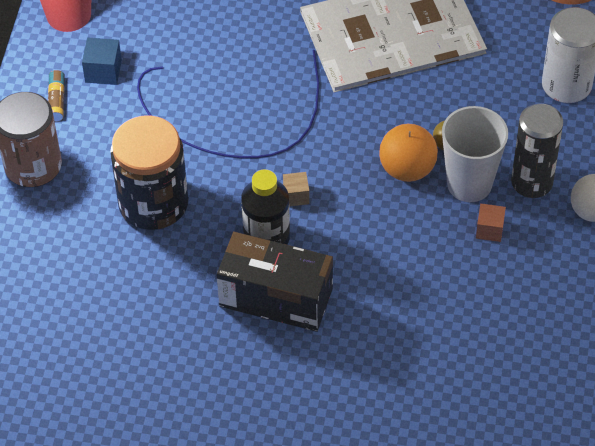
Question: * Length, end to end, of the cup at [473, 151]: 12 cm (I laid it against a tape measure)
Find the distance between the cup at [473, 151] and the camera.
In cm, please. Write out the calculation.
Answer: Actual span ≈ 12.0 cm, as given
Endpoints: (454, 196), (483, 107)
Apparent span = √((483 − 454)² + (196 − 107)²) = 94 px
Focal length ≈ 1940 px
Depth = focal length × actual span ÷ apparent span = 1940 × 12.0 ÷ 94 = 247.7 cm
